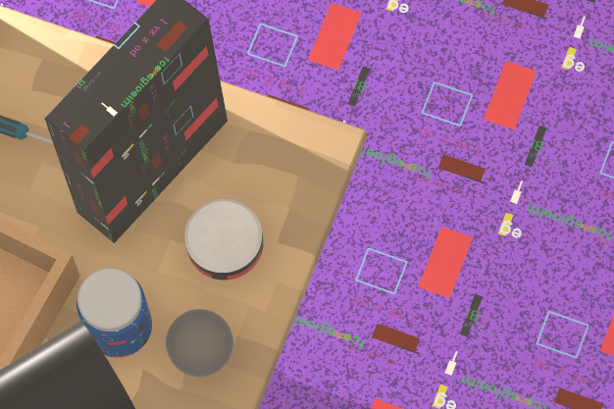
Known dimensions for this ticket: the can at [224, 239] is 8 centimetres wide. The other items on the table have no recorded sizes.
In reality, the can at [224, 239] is 8 centimetres wide.
